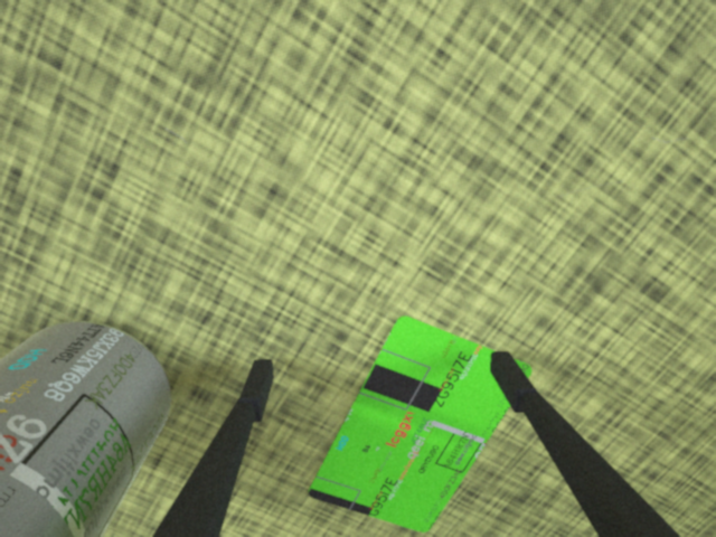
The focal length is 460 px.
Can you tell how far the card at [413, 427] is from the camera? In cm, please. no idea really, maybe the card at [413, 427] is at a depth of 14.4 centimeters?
17.3 cm
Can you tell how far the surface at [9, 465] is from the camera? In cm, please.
9.7 cm
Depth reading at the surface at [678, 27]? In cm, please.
13.1 cm
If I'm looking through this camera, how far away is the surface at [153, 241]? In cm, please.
14.7 cm
